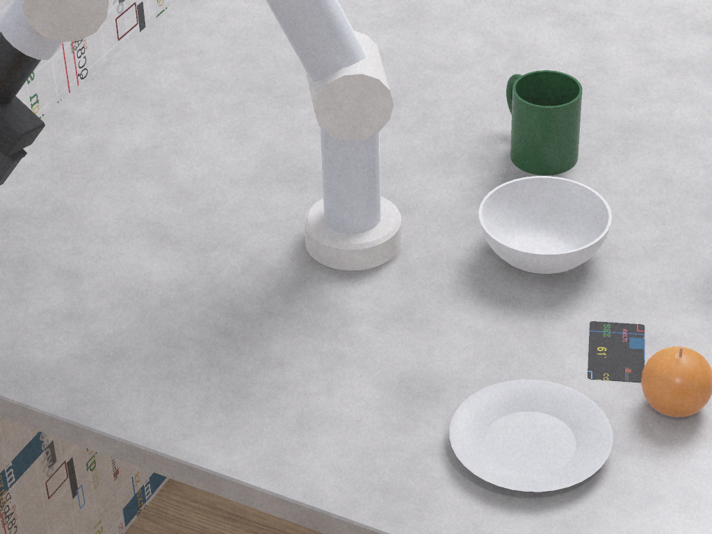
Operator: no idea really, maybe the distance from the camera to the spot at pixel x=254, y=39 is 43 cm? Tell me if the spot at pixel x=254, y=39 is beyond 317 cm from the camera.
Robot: No.
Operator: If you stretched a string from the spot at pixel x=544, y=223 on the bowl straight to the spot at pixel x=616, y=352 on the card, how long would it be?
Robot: Somewhere around 21 cm.
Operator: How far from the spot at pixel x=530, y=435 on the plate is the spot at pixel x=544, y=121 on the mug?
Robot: Looks like 43 cm.
